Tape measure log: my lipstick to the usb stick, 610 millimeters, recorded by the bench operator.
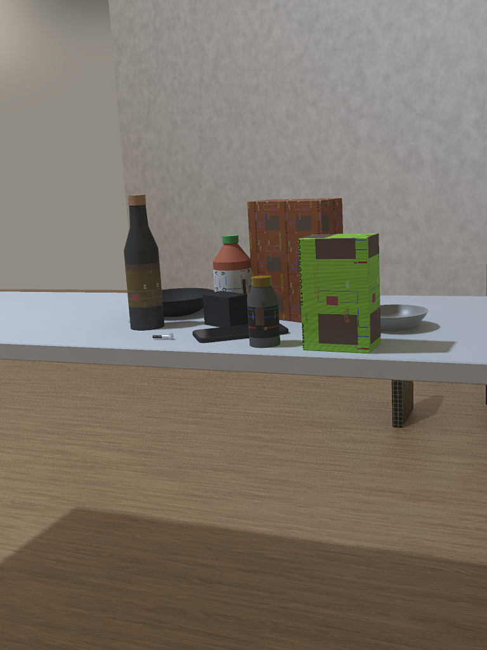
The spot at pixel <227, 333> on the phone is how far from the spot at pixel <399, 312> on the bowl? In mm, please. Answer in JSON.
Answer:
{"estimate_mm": 292}
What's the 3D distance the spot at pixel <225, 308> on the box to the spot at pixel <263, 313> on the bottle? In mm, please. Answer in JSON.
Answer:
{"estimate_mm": 170}
